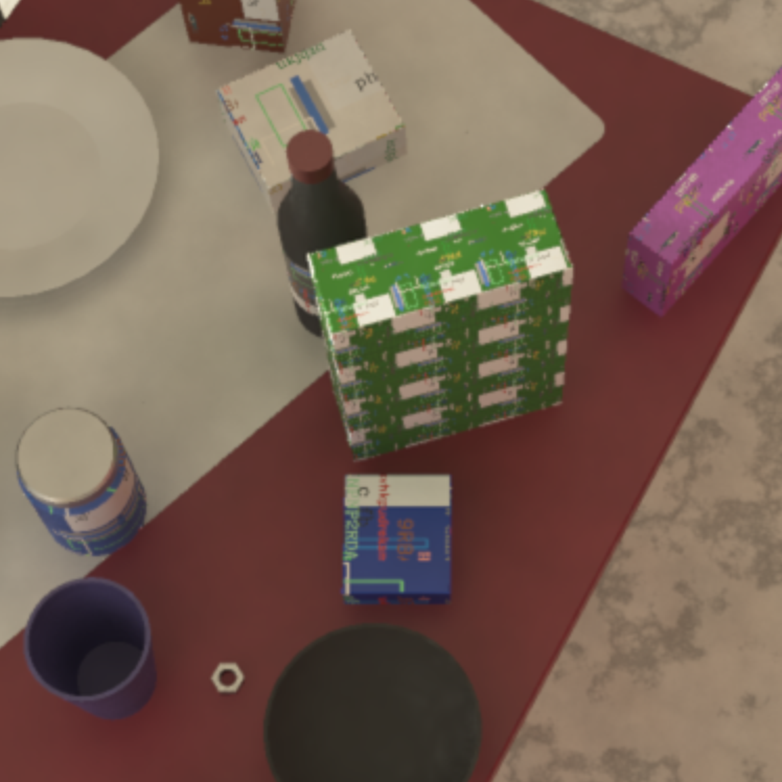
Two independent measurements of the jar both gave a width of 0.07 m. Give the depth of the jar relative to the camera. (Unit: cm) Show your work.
True size ~ 7.0 cm (given)
Endpoints: (33, 505), (128, 458)
Size in pixels = sqrt((128 - 33)**2 + (505 - 458)**2) = 106 px
Focal length ~ 2030 px
Distance = focal length * true size / size in pixels = 2030 * 7.0 / 106 = 134.1 cm
